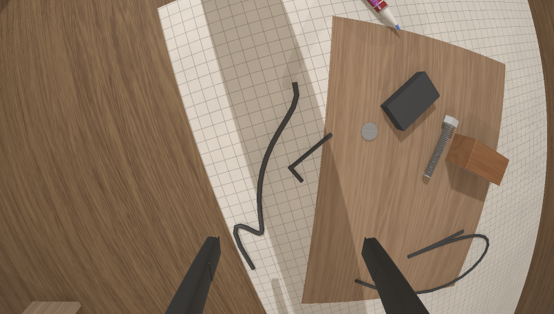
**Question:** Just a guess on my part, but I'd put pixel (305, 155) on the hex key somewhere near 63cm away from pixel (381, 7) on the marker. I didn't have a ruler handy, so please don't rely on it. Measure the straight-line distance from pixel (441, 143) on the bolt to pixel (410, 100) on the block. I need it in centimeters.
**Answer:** 7.2cm

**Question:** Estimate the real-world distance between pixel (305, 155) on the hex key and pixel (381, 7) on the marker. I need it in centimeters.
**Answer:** 18.5cm

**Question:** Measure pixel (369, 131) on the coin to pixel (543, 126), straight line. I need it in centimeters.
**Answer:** 36.3cm

